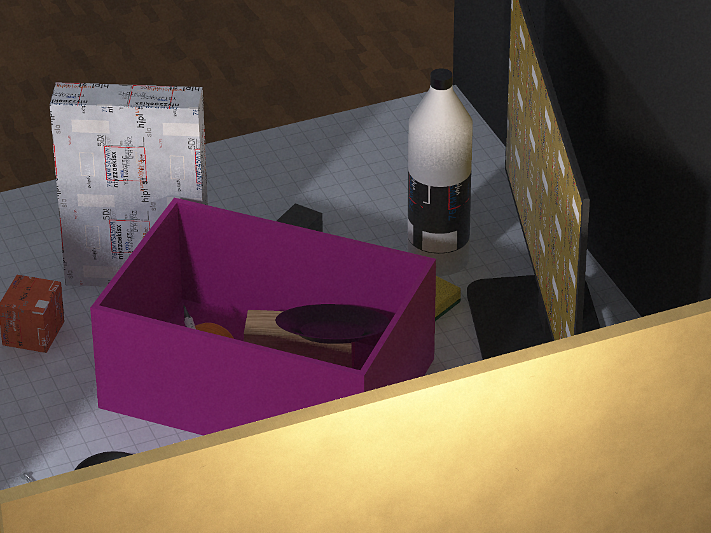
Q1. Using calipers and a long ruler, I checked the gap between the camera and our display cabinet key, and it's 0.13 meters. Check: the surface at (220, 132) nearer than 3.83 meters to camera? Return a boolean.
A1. false

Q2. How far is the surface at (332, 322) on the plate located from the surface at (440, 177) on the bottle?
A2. 0.27 meters

